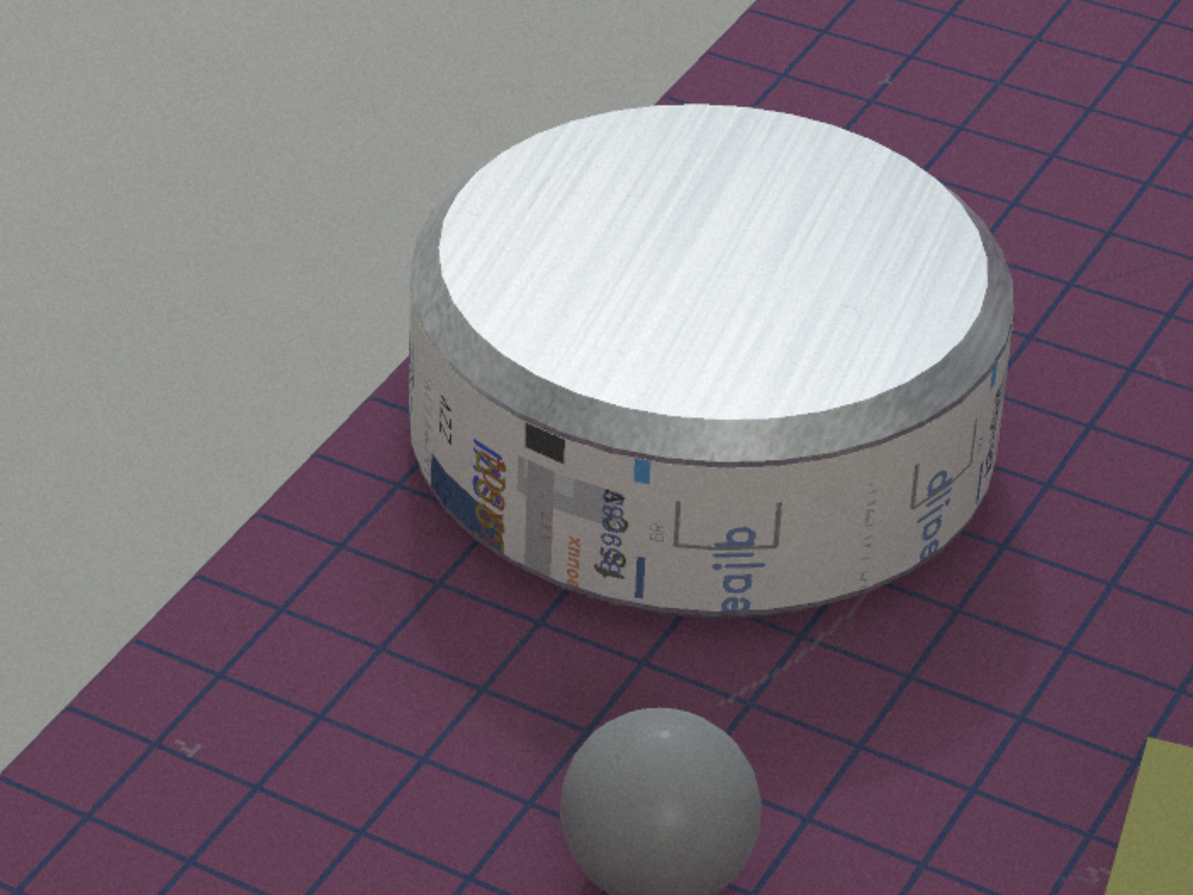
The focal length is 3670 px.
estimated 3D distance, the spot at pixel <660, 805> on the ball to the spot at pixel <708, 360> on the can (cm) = 7.4
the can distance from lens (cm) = 49.9
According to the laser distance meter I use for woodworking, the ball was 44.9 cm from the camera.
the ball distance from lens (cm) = 44.9
